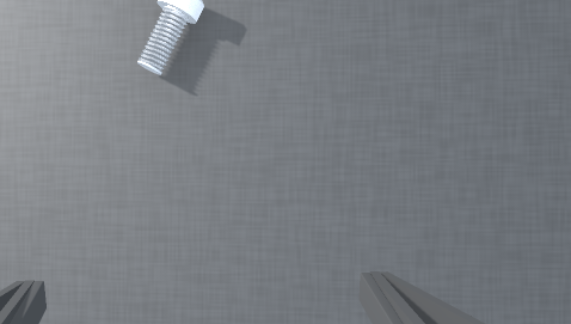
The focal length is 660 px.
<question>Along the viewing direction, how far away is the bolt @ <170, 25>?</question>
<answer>367 mm.</answer>
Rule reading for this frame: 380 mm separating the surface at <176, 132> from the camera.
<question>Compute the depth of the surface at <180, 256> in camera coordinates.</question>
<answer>374 mm.</answer>
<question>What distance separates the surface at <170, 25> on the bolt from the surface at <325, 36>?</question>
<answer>89 mm.</answer>
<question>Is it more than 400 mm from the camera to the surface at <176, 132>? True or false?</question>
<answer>False.</answer>
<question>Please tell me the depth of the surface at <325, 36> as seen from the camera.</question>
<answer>387 mm.</answer>
